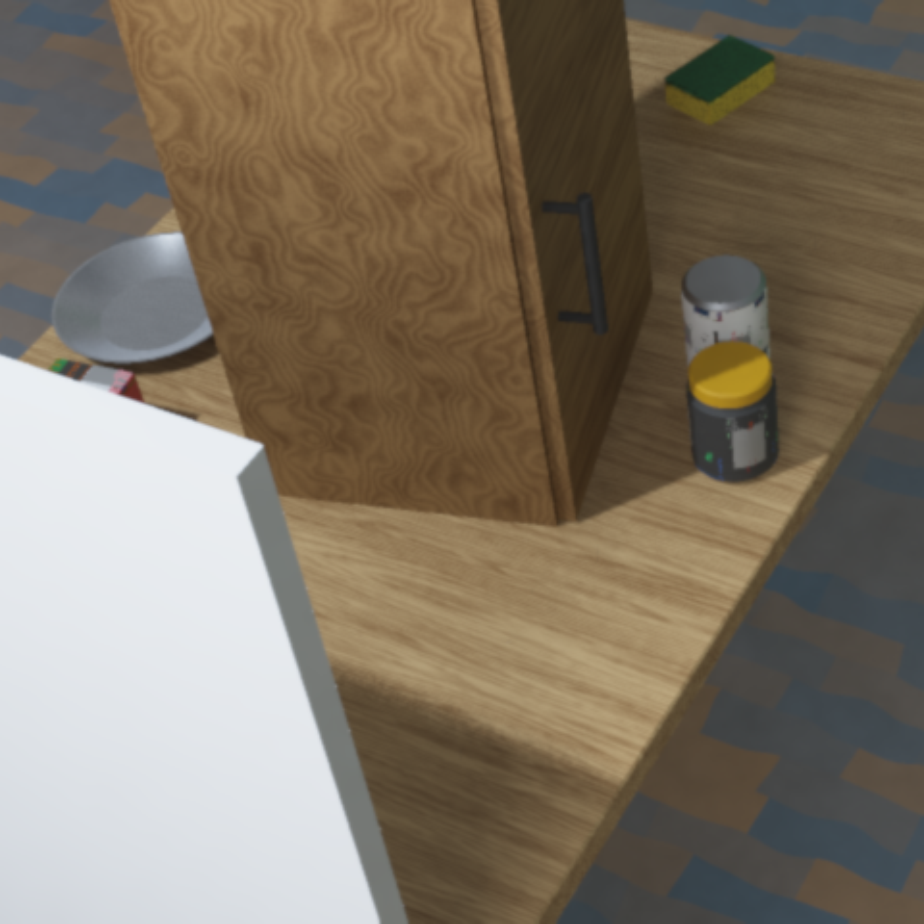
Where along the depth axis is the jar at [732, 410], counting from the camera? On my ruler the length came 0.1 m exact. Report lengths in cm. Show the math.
True size = 10.0 cm (as stated)
Opposite edges: (726, 341), (739, 479)
Apparent size = sqrt((739 - 726)^2 + (479 - 341)^2) = 139 px
Focal length: about 1970 px
Depth = focal length * true size / apparent size = 1970 * 10.0 / 139 = 141.7 cm
